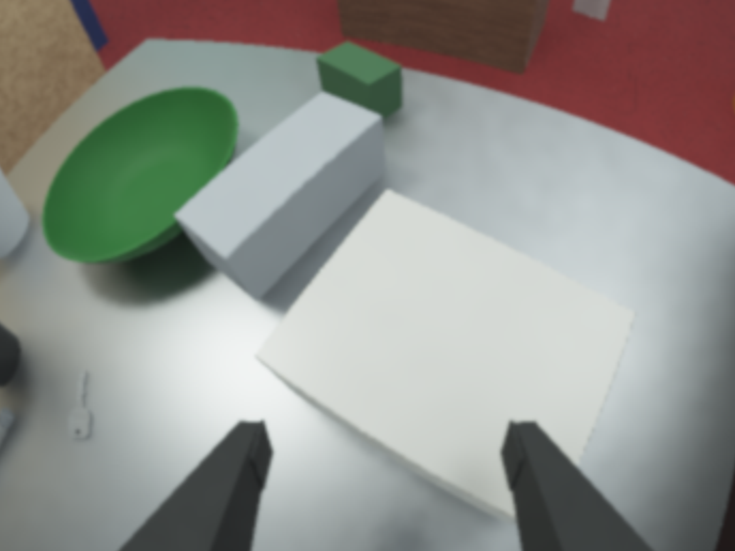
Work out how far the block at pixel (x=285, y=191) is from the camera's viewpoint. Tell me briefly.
23.2 centimeters from the camera.
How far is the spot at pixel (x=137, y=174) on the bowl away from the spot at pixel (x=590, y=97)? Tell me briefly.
Somewhere around 146.6 centimeters.
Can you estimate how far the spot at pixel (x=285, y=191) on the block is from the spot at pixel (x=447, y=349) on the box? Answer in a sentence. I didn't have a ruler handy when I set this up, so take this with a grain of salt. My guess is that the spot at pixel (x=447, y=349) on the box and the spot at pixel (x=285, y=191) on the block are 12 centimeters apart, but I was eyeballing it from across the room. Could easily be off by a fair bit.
My estimate is 13 centimeters.
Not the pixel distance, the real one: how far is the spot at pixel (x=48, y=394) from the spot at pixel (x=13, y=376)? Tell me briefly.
roughly 5.1 centimeters
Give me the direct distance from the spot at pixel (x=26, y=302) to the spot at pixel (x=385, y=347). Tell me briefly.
Straight line: 32.6 centimeters.
